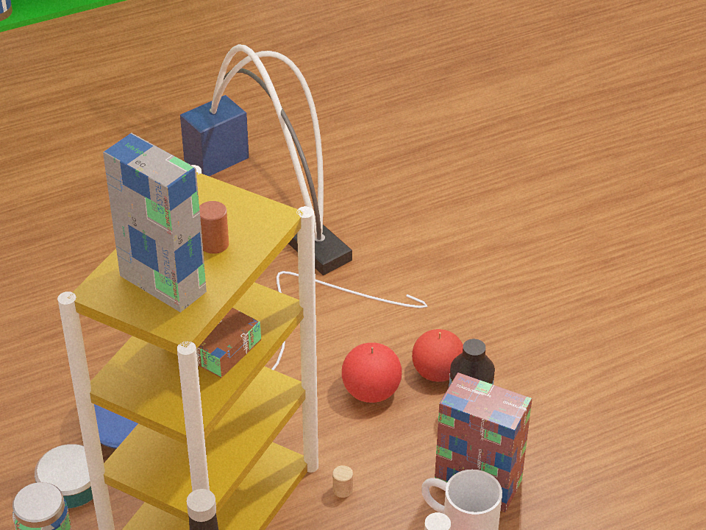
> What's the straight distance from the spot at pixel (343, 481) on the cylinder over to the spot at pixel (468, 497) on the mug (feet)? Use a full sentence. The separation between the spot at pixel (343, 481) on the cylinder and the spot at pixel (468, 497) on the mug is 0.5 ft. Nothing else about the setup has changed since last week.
Taking depth into account, the spot at pixel (343, 481) on the cylinder and the spot at pixel (468, 497) on the mug are 0.5 ft apart.
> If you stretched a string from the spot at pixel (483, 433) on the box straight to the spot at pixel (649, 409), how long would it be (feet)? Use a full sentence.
From the spot at pixel (483, 433) on the box to the spot at pixel (649, 409) it is 1 ft.
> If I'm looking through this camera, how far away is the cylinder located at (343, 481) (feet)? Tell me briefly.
The cylinder located at (343, 481) sits 6.1 ft from the camera.
